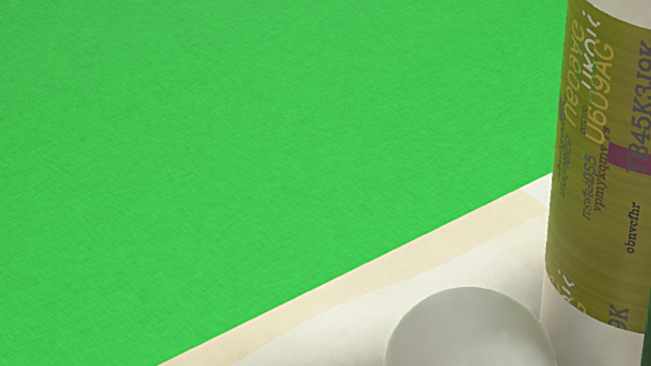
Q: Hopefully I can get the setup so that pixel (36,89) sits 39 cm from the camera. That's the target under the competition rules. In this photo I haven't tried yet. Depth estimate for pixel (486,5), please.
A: 264 cm.
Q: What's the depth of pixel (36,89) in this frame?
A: 243 cm.
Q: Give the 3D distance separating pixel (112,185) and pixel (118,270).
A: 19 cm.
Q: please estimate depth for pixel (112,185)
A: 223 cm.
